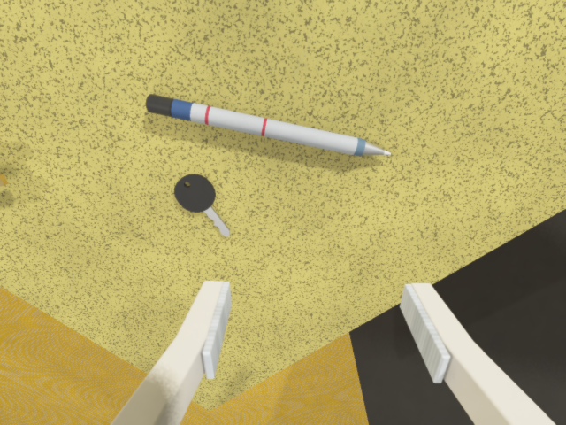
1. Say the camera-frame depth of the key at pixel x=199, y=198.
19.7 centimetres
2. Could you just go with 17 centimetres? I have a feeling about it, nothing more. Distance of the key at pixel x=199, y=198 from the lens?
19.7 centimetres
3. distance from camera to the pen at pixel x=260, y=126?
16.9 centimetres
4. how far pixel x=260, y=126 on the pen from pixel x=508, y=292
57.7 centimetres
